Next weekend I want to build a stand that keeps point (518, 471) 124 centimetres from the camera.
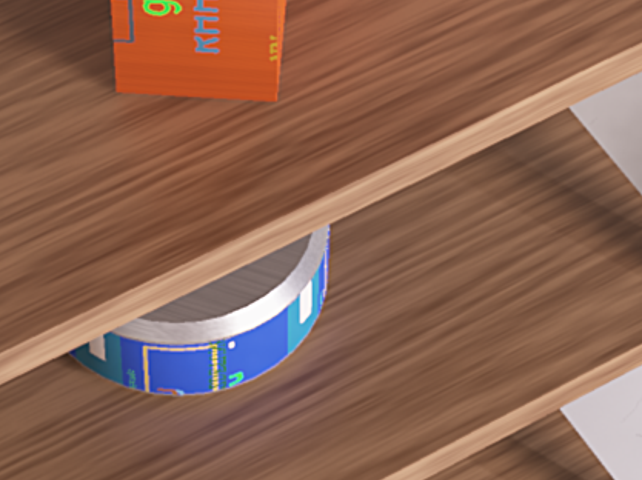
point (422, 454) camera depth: 84 centimetres
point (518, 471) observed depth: 101 centimetres
